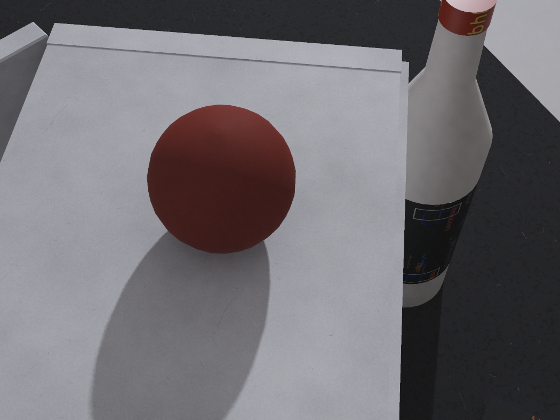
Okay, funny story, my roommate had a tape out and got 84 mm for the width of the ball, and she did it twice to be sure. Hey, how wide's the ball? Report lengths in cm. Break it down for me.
Actual size ~ 8.4 cm (given)
So the width is 8.4 cm.
